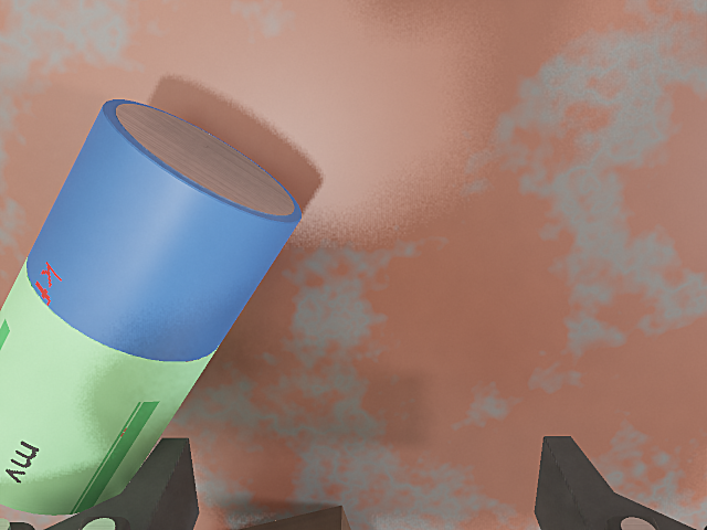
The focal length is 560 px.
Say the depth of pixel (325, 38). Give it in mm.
96 mm
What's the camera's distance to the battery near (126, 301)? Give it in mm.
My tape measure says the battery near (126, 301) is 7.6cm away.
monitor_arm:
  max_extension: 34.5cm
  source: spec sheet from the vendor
76 mm
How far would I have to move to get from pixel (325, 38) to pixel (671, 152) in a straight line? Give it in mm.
66 mm
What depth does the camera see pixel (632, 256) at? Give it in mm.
108 mm
